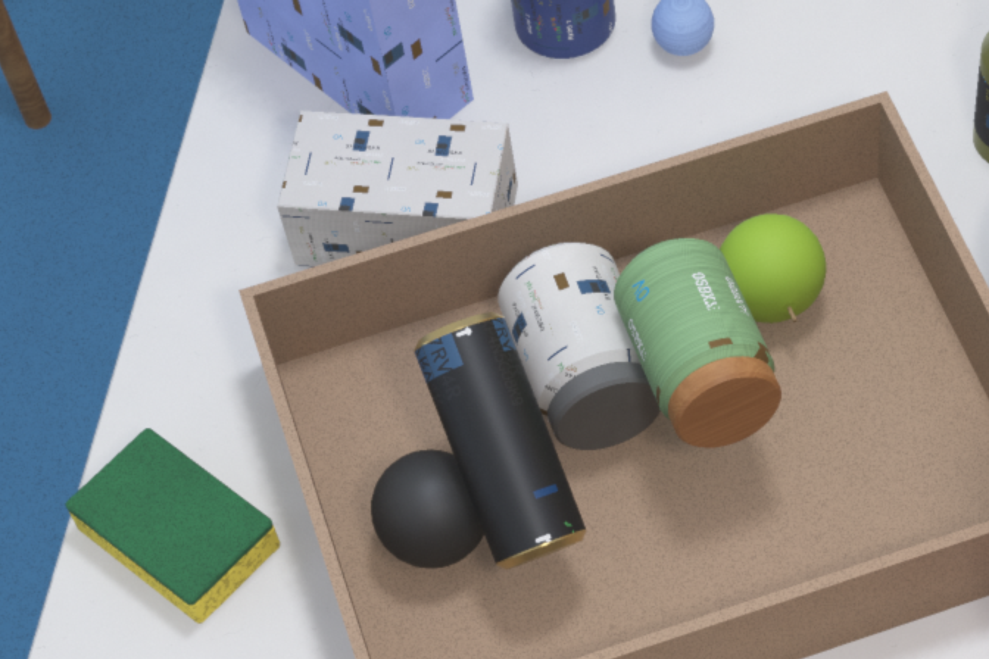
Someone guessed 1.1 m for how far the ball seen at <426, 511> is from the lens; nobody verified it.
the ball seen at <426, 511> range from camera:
1.3 m
